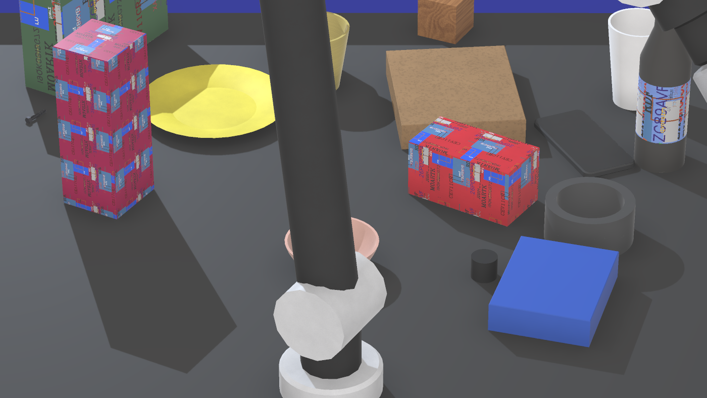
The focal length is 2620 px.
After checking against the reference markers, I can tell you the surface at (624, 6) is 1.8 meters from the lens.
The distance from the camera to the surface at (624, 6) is 1.8 meters.
